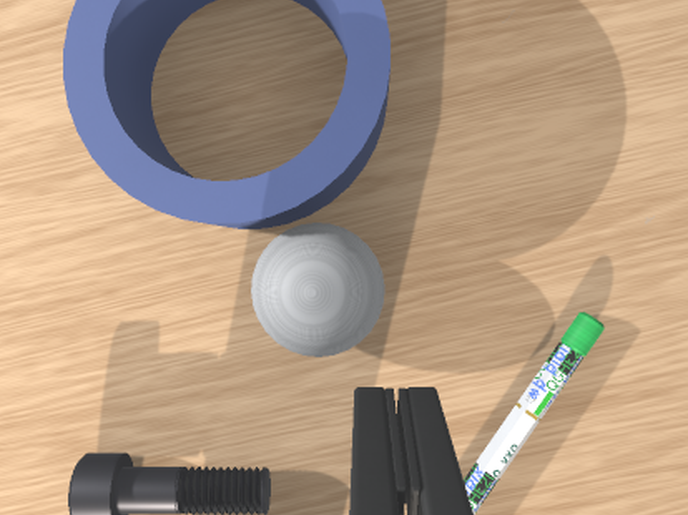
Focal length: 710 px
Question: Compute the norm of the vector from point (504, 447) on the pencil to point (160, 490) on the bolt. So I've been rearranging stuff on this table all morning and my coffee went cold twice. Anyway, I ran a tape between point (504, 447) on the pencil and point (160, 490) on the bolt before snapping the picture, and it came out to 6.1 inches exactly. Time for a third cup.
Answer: 6.1 inches

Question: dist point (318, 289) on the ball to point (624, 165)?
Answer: 6.3 inches

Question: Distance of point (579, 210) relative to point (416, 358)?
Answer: 4.1 inches

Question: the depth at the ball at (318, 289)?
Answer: 11.2 inches

